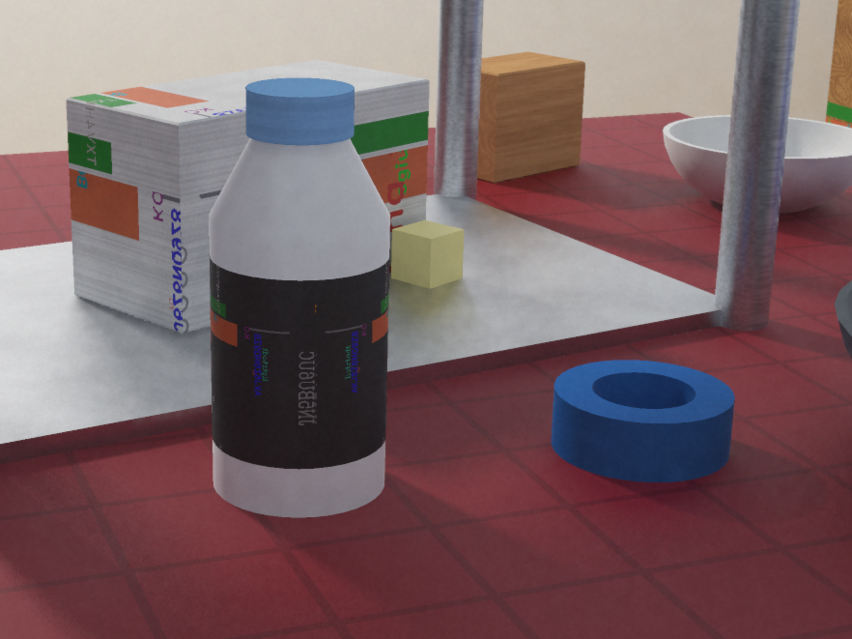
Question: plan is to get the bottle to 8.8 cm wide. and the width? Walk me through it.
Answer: Depth ≈ 45.4 cm
Edges: (210, 297), (388, 297)
Span in the image = 388 - 210 = 178 px
Focal length ≈ 1620 px
True span = depth · span in the image / focal length = 45.4 · 178 / 1620 = 5.0 cm
